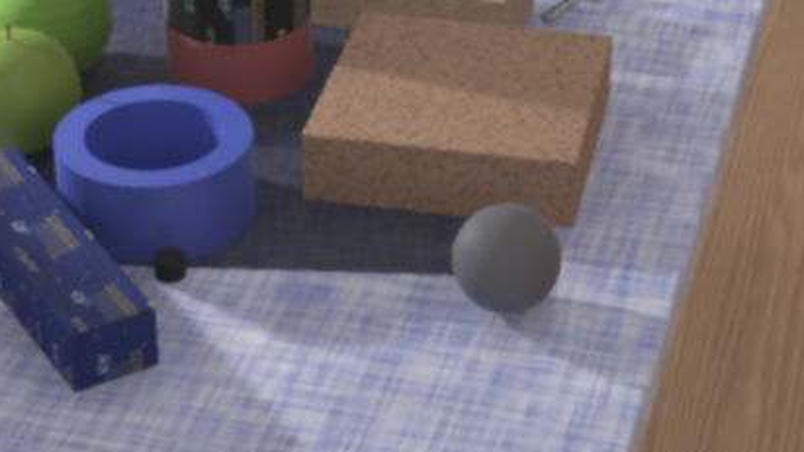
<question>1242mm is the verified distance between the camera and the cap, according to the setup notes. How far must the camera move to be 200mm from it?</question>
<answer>1042mm</answer>
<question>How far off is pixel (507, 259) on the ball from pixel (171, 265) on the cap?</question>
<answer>183mm</answer>
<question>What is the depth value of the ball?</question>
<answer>1193mm</answer>
